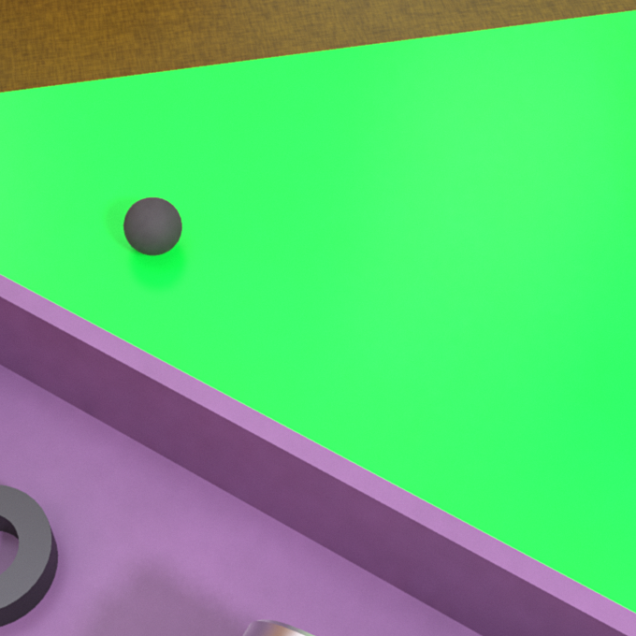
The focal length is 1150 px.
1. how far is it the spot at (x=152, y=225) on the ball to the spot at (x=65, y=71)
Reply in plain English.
approx 1387 mm
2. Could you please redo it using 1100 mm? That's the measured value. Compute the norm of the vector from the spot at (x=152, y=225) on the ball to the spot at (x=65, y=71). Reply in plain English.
Straight line: 1100 mm.
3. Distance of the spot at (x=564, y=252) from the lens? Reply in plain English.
Depth: 501 mm.
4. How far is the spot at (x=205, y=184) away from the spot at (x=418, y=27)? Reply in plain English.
Straight line: 1121 mm.
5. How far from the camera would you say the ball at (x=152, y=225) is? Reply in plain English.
It's 474 mm away.
